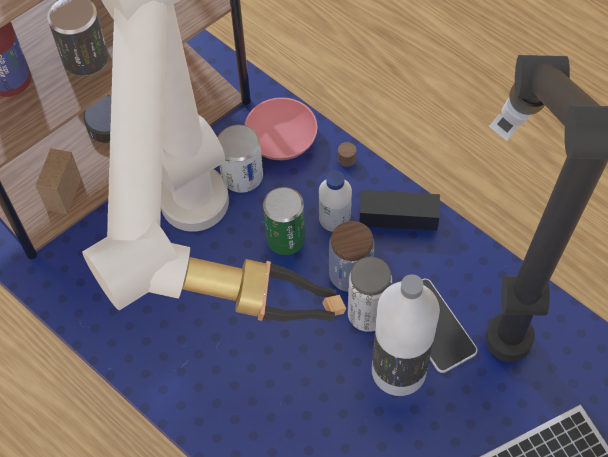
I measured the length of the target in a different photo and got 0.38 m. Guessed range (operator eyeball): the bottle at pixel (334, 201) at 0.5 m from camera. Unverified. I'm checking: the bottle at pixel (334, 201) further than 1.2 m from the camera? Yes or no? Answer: Yes.
